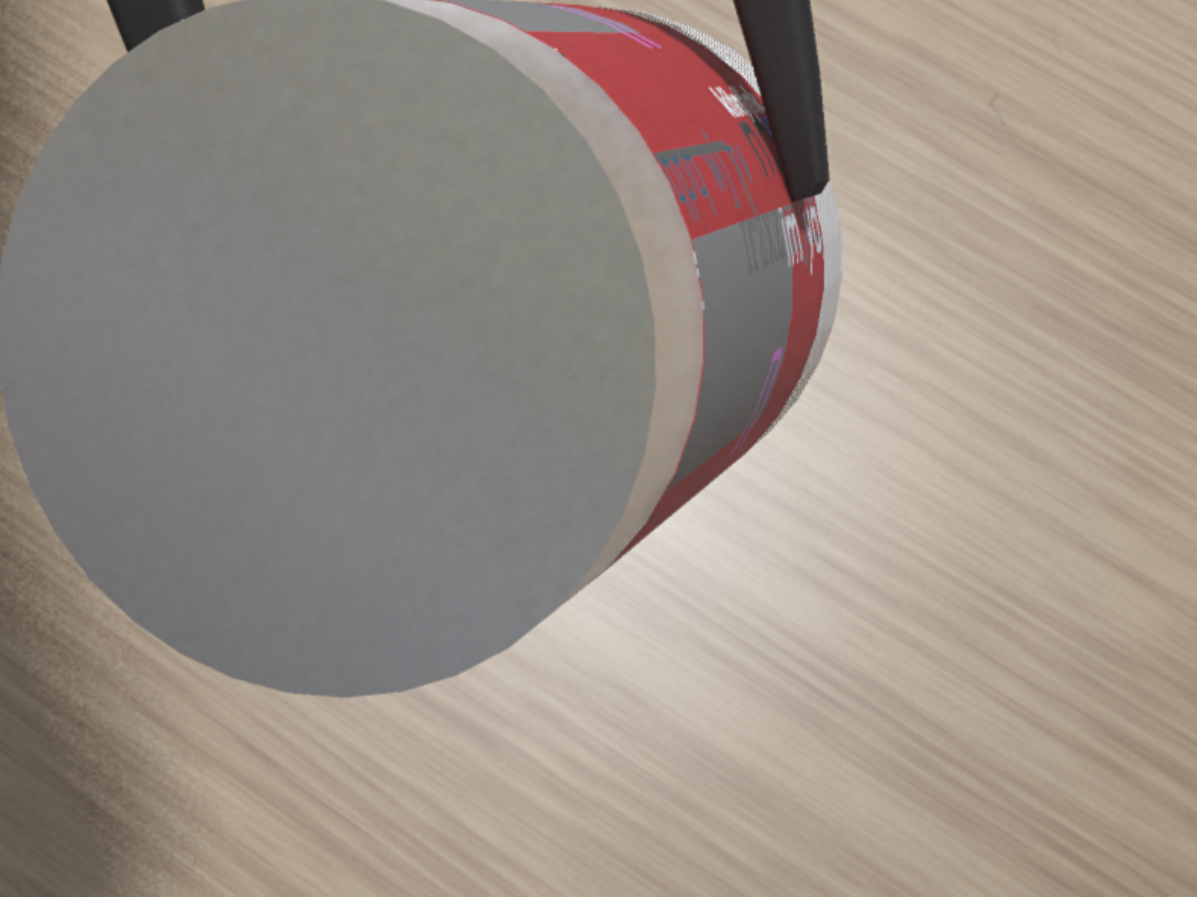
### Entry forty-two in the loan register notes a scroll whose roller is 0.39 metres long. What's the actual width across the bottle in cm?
Roughly 4.9 cm.

